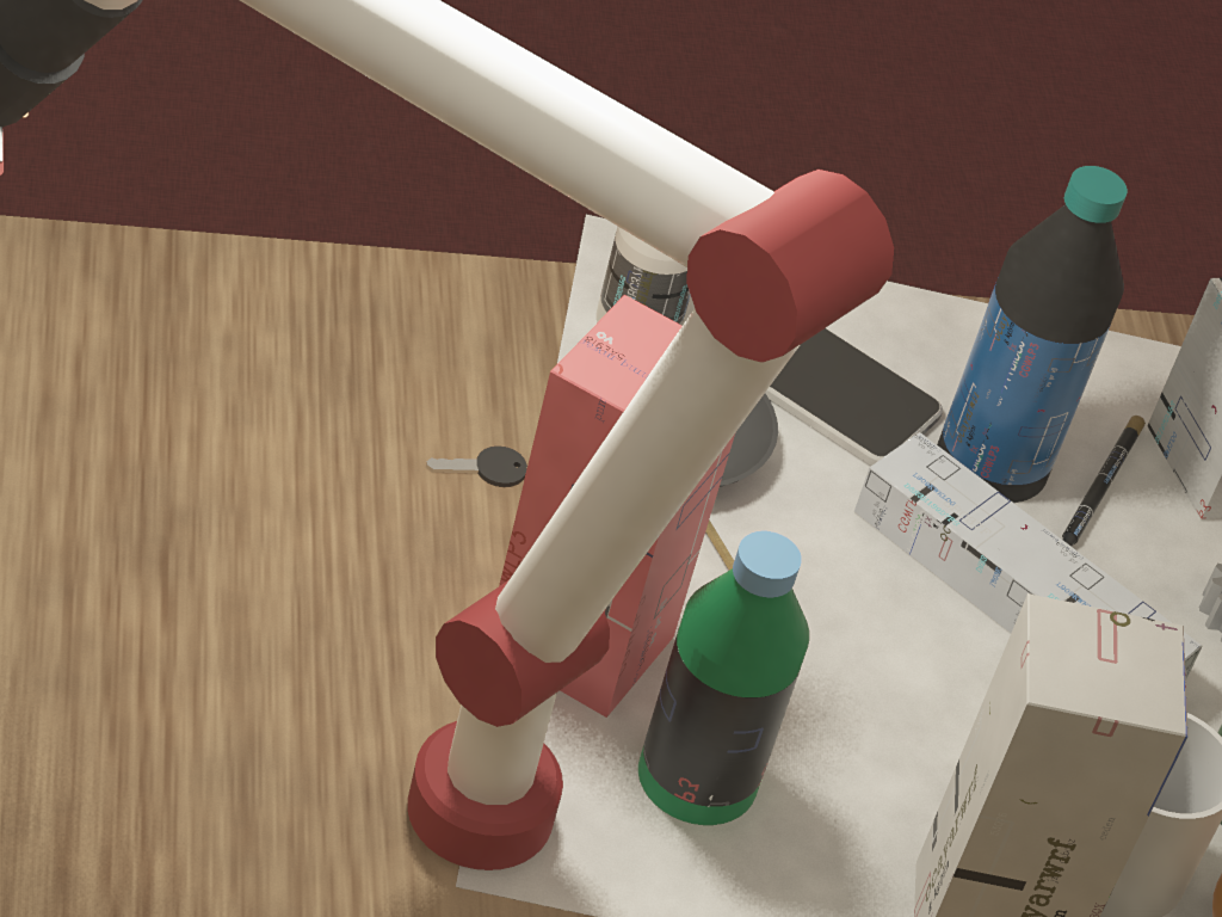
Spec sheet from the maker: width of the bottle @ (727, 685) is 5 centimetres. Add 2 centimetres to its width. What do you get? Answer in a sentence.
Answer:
That comes to 7 centimetres.
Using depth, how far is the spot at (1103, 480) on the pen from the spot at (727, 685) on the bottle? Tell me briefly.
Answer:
31 centimetres
